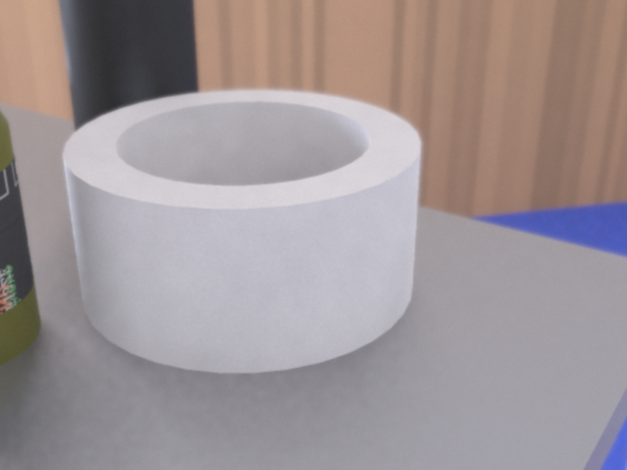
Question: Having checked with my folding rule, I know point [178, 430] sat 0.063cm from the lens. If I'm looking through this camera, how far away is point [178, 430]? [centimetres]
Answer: 0.063cm can't be right. It looks like about 19.8cm.

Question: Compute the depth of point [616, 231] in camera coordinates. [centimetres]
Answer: around 387.1cm

